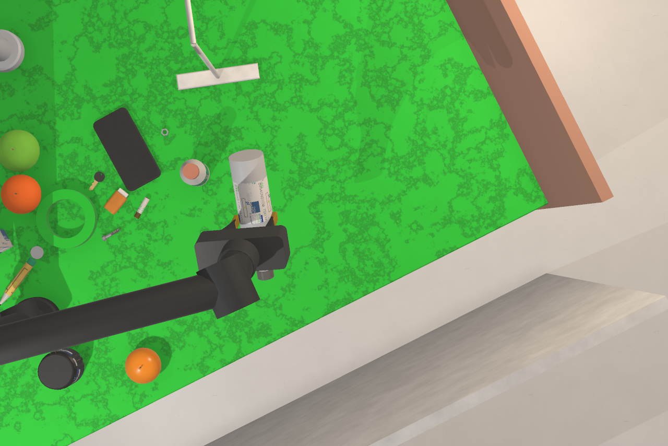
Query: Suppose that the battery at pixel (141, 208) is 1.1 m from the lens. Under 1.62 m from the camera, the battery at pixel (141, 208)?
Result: Yes
